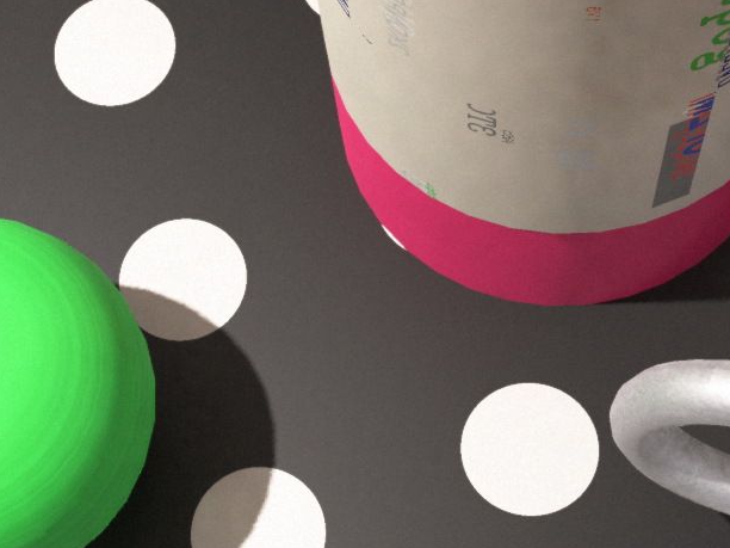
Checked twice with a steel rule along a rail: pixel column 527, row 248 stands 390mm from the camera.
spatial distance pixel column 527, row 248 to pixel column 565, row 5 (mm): 107
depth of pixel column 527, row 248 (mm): 390
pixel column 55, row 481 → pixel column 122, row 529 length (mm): 58
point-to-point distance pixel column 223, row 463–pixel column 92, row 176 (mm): 76
